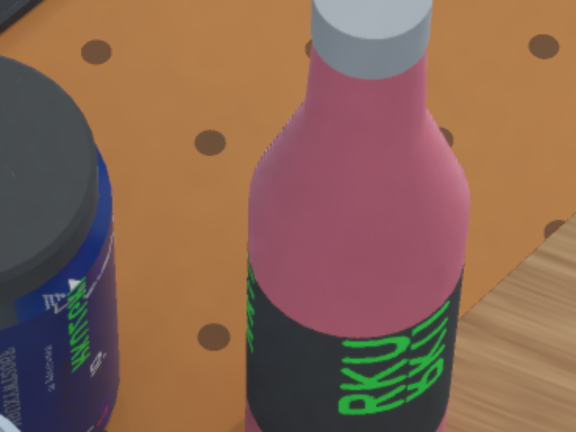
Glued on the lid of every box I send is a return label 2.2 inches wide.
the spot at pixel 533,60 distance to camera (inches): 44.2
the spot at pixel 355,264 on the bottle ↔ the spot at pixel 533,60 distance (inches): 9.3
